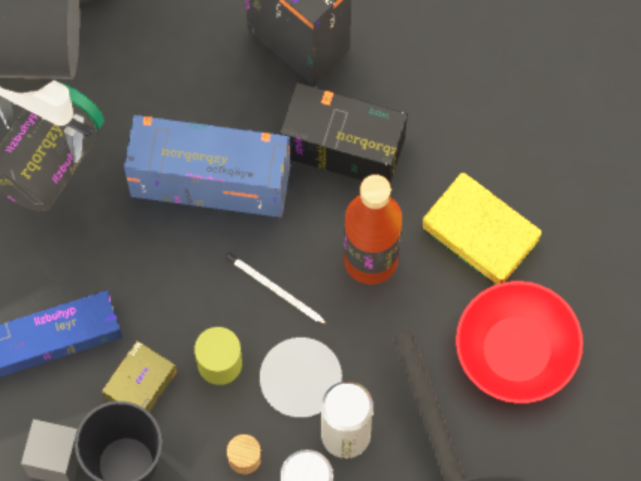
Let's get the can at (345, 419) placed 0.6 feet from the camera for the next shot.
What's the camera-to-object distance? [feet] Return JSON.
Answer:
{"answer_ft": 7.8}
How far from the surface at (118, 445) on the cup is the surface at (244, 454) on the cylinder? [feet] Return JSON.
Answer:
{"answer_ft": 0.5}
